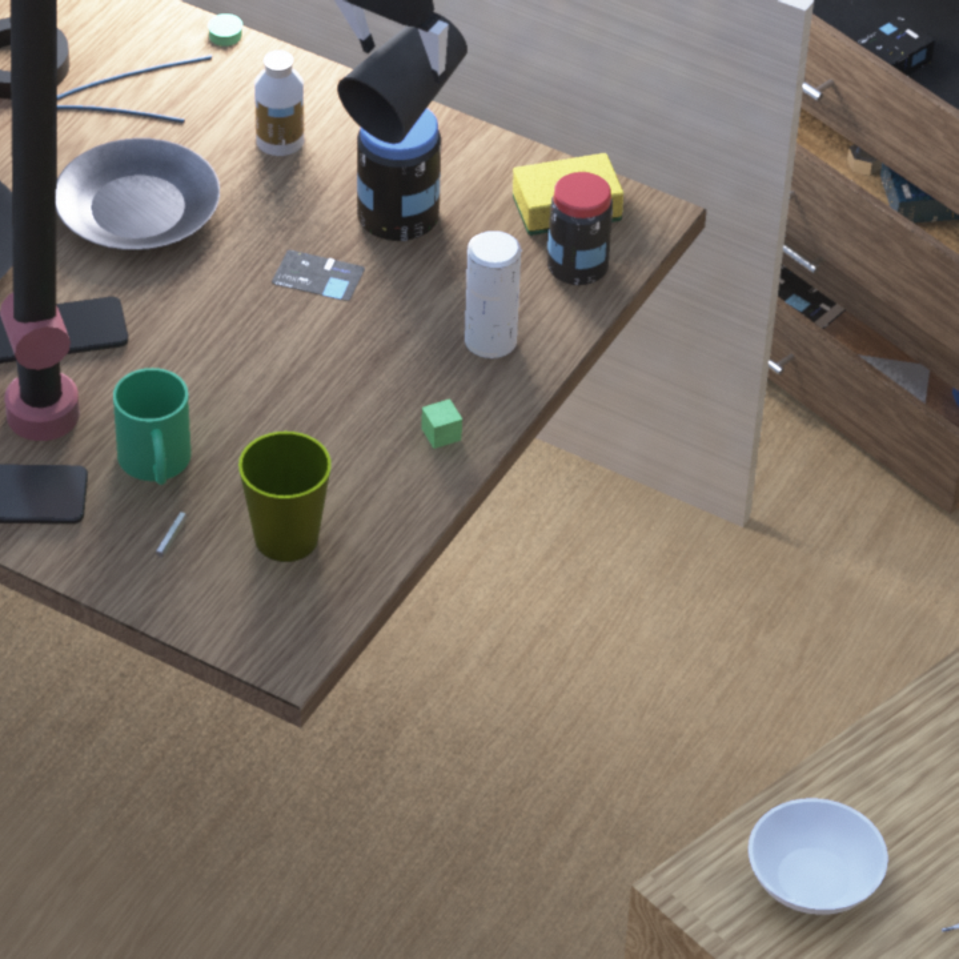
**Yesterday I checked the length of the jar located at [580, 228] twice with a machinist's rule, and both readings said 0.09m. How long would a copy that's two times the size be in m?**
0.18

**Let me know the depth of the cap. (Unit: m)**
2.93

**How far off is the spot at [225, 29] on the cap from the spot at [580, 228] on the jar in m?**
0.42

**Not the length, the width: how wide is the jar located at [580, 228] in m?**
0.05

